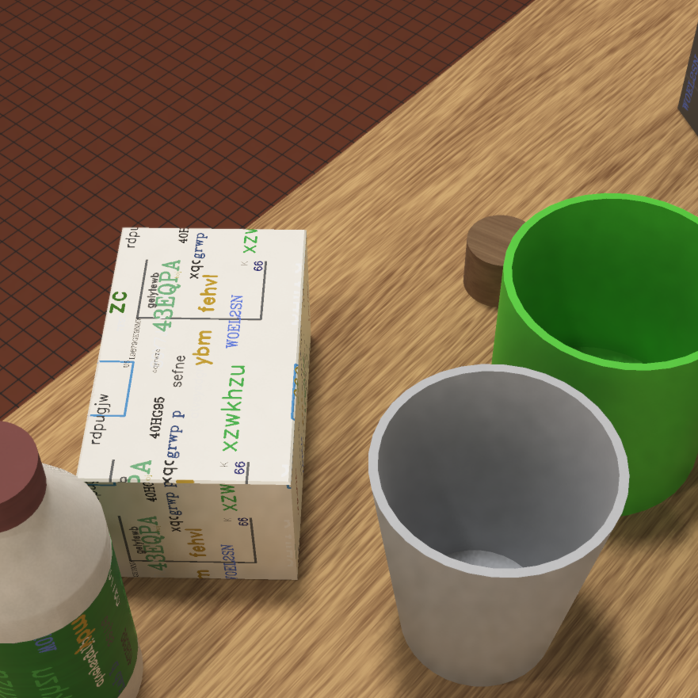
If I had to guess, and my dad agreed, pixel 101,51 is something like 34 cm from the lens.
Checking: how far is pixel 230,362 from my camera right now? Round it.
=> The z-distance from the camera to pixel 230,362 is 47 cm.
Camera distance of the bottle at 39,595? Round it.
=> Along the camera's viewing axis, the bottle at 39,595 is 38 cm out.
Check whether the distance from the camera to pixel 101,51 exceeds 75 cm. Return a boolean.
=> true
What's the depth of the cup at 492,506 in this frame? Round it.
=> The cup at 492,506 has a depth from the camera of 47 cm.
